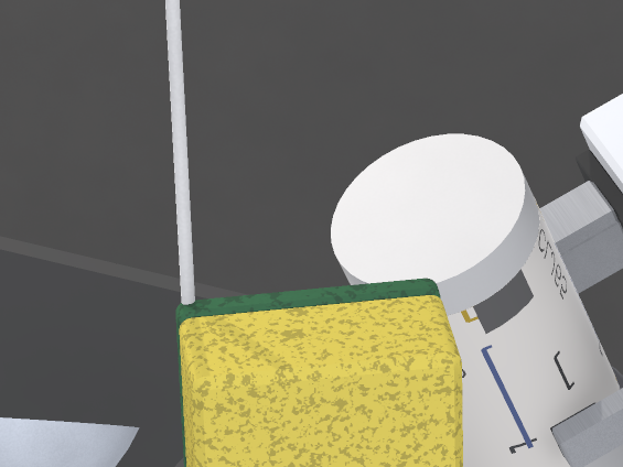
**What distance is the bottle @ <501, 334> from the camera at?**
1189mm or so.

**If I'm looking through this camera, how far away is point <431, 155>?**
It's roughly 1206mm from the lens.

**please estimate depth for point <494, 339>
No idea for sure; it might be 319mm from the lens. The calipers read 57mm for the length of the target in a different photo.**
About 1189mm.

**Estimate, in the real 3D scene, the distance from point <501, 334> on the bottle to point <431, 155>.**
Roughly 62mm in a straight line.

